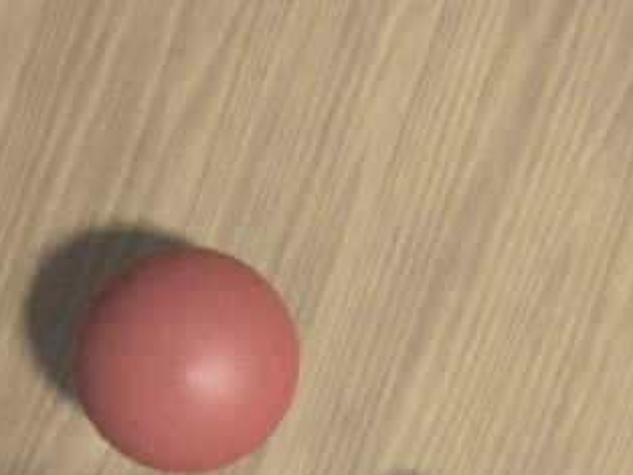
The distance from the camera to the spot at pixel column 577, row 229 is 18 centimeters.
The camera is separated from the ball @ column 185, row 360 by 12.8 centimeters.
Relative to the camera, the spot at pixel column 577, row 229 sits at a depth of 18 centimeters.
